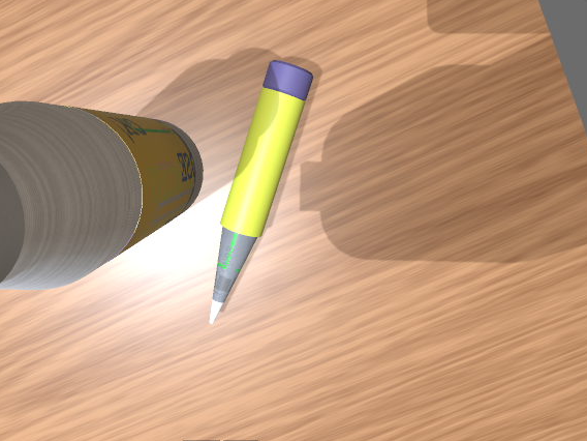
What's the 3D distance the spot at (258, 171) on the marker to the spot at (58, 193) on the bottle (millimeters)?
The 3D distance between the spot at (258, 171) on the marker and the spot at (58, 193) on the bottle comes to 95 mm.

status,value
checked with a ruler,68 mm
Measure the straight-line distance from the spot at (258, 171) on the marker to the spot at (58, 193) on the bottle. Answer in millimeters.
The segment joining the spot at (258, 171) on the marker and the spot at (58, 193) on the bottle has a length of 68 mm.

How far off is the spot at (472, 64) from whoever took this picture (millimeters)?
The spot at (472, 64) is at a depth of 132 mm.

